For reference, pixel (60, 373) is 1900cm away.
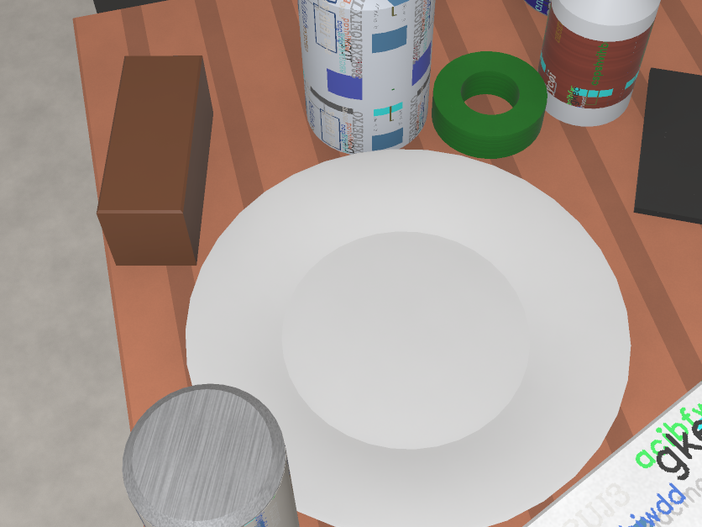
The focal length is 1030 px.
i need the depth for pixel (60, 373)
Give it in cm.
Roughly 140.3cm. The 1900cm figure must have the wrong number or unit.
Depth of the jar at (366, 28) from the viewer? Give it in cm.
around 48.1cm
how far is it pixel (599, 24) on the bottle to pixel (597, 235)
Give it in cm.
around 10.6cm
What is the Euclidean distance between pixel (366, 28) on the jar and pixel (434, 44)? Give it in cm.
around 13.9cm
